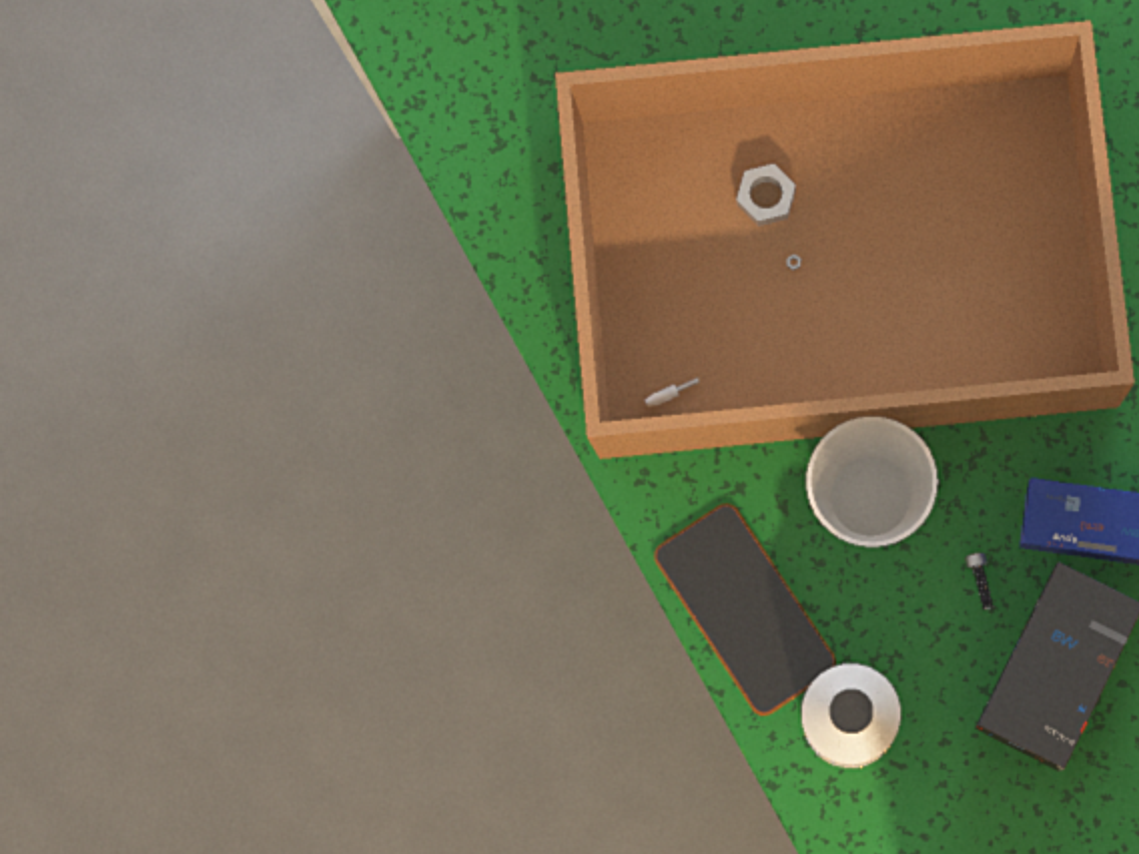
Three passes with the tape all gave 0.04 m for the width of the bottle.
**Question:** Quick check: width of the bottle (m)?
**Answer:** 0.04 m wide.

